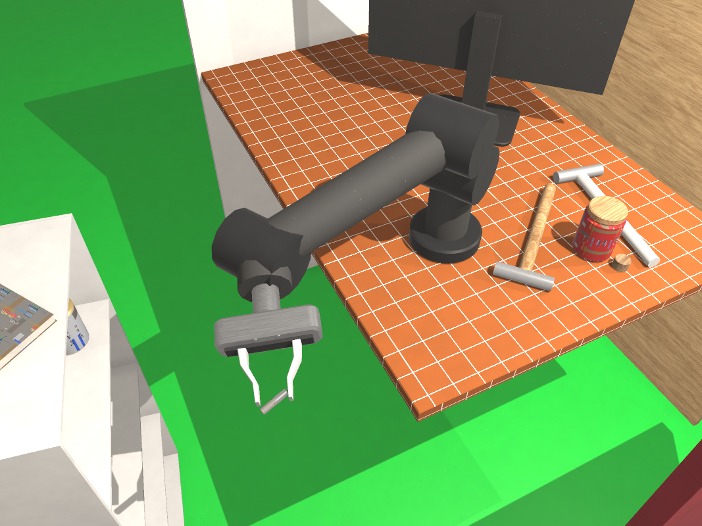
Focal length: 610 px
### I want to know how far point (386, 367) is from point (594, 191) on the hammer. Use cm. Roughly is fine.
63cm

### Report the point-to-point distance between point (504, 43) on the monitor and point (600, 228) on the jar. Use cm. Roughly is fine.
50cm

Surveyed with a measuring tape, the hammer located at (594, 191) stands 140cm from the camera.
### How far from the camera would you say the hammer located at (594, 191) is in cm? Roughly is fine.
140cm

